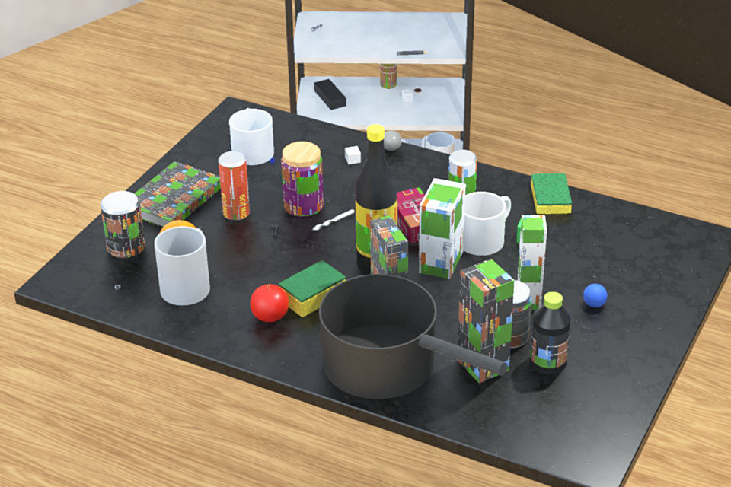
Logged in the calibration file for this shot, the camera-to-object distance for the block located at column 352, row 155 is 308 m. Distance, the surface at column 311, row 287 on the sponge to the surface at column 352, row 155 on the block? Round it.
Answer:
46 centimetres.
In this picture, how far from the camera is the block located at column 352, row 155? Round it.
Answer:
Roughly 308 centimetres. The 308 m figure must have the wrong number or unit.
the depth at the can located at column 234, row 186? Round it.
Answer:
289 centimetres.
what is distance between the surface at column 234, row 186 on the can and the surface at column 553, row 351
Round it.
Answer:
73 centimetres.
